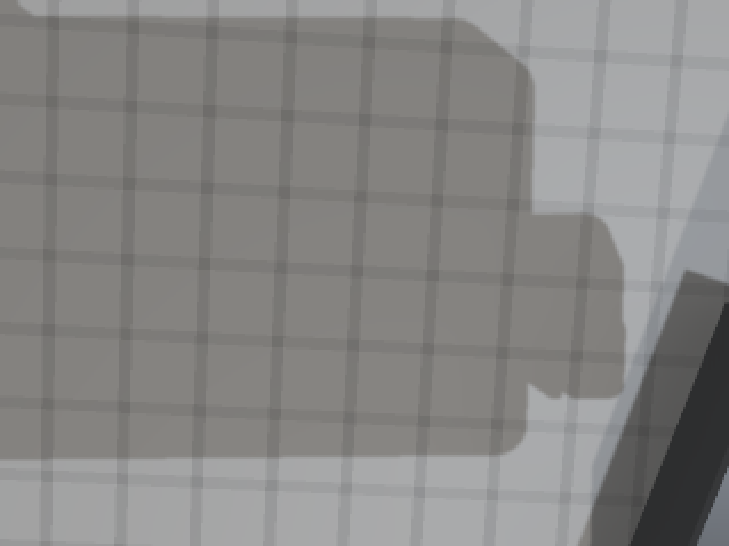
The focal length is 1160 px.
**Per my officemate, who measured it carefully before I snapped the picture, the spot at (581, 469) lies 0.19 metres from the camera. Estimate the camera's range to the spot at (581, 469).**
The depth of the spot at (581, 469) is 0.19 metres.

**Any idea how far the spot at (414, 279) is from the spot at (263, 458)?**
Straight-line distance, the spot at (414, 279) to the spot at (263, 458): 0.038 metres.

